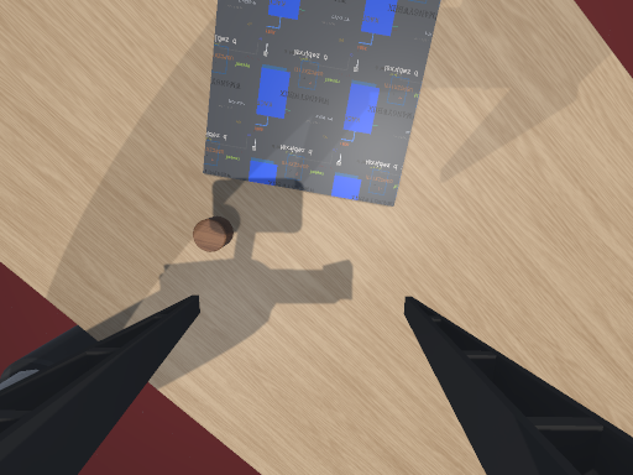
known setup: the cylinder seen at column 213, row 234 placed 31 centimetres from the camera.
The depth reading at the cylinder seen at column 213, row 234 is 31 centimetres.
